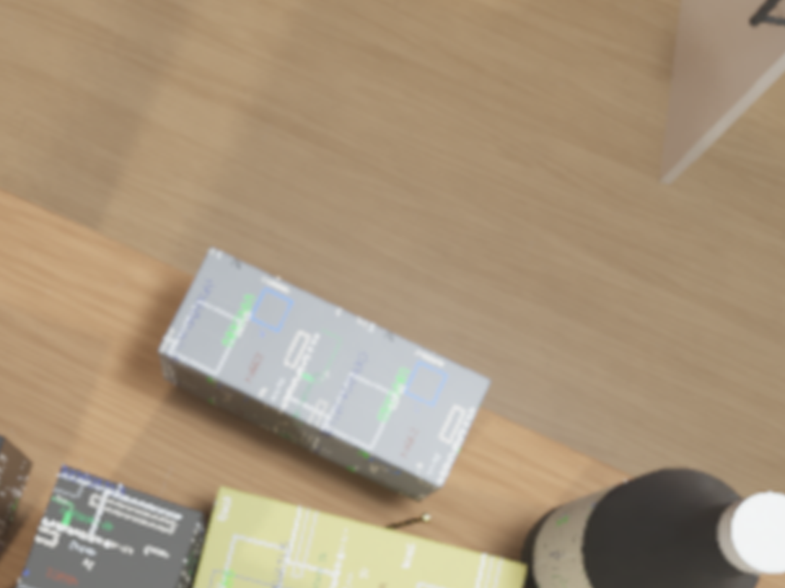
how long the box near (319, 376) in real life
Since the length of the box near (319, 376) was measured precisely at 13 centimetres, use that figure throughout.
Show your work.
Real size ≈ 13.0 cm (your figure)
There's nothing to calculate: the length is 13.0 cm.
